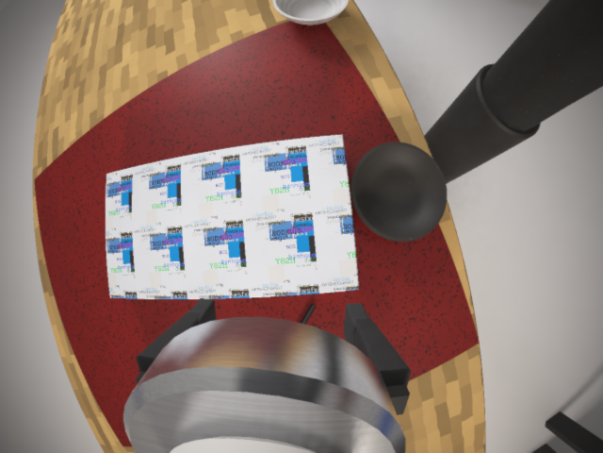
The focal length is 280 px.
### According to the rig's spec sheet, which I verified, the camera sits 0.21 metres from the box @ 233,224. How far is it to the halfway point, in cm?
10.5 centimetres

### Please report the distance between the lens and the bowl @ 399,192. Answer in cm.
23.1 centimetres

